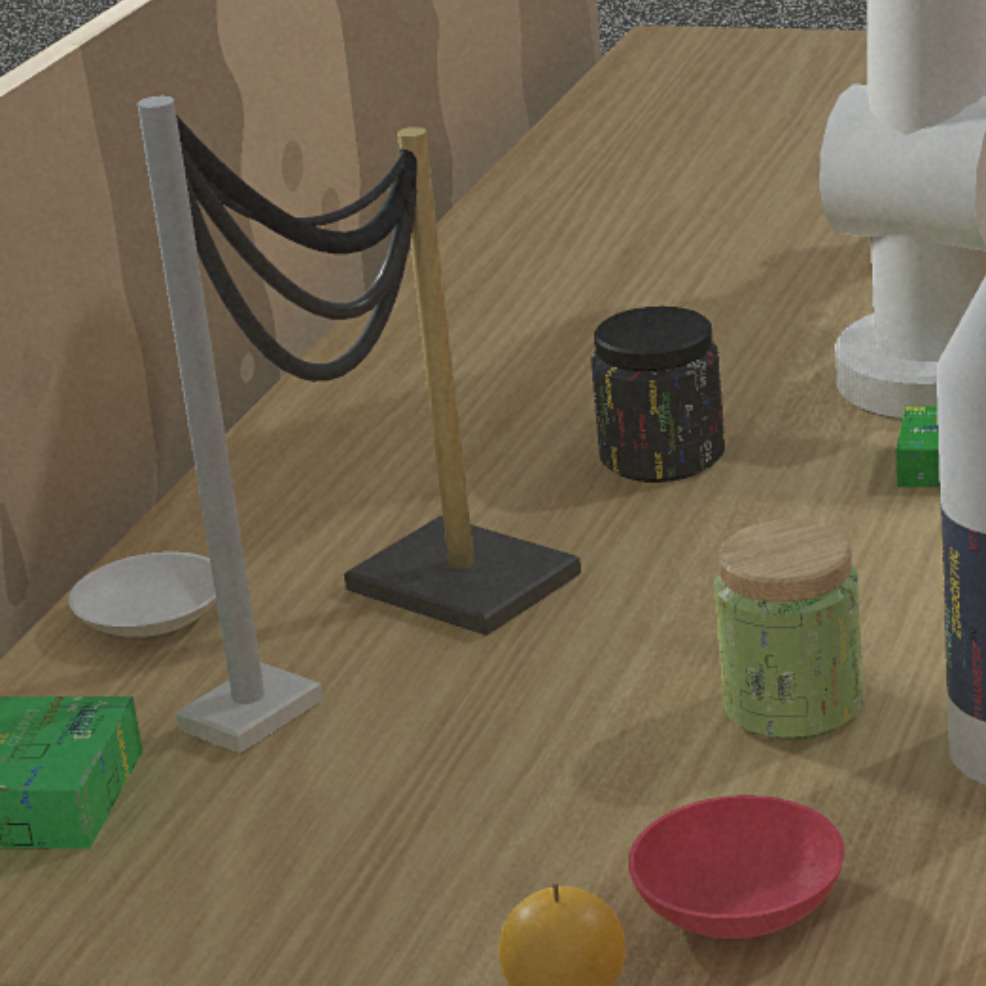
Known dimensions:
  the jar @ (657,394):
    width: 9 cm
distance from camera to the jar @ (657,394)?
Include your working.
Actual size ≈ 9.0 cm (your figure)
Endpoints: (594, 399), (720, 389)
Size in pixels = √((720 − 594)² + (399 − 389)²) = 126 px
Focal length ≈ 2770 px
Depth = focal length × actual size / size in pixels = 2770 × 9.0 / 126 = 197.9 cm
